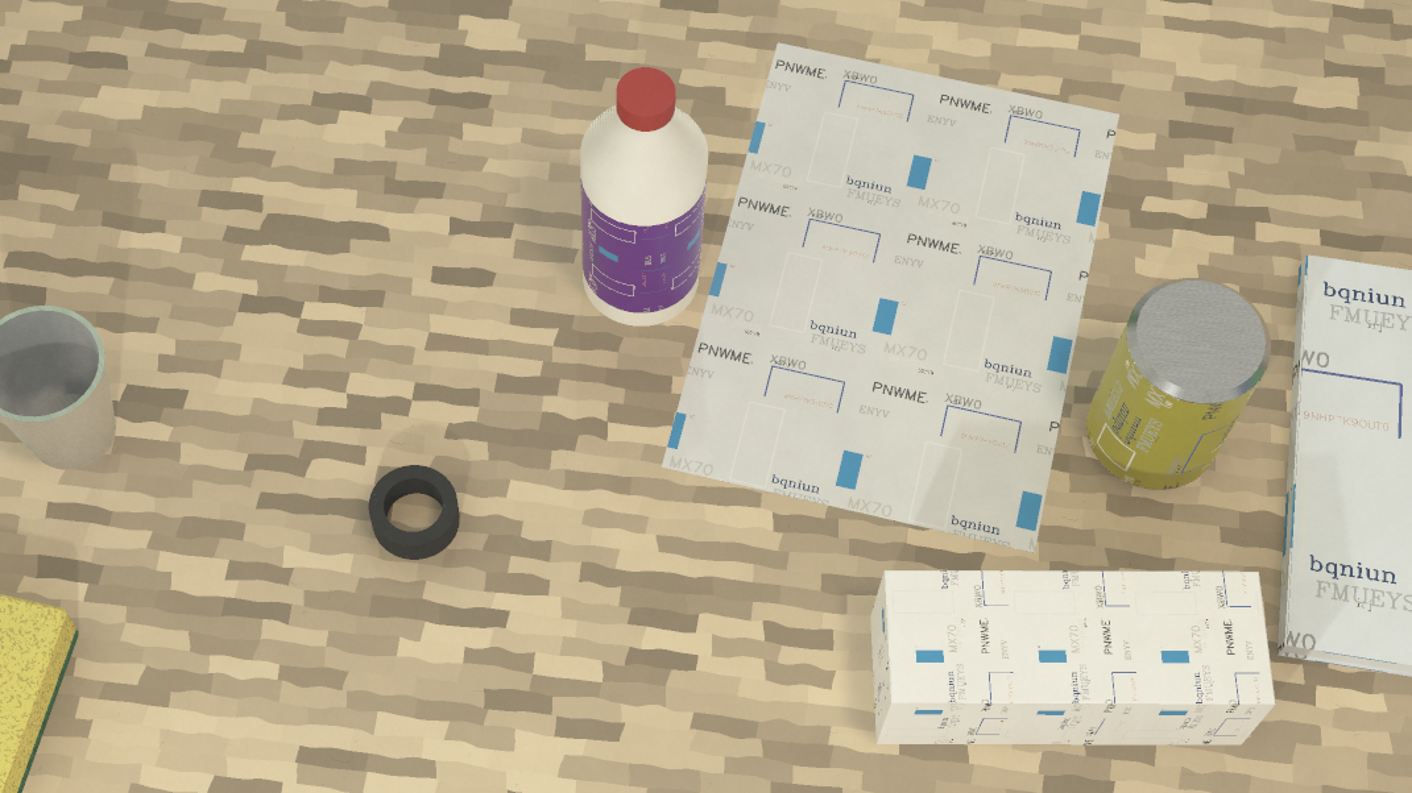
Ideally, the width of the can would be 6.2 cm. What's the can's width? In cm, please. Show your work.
Depth ≈ 111.0 cm
Edge pixels: (1115, 349), (1237, 417)
Span in pixels = √((1237 − 1115)² + (417 − 349)²) = 140 px
Focal length ≈ 2150 px
Physical span = depth × span in pixels ÷ focal length = 111.0 × 140 ÷ 2150 = 7.2 cm
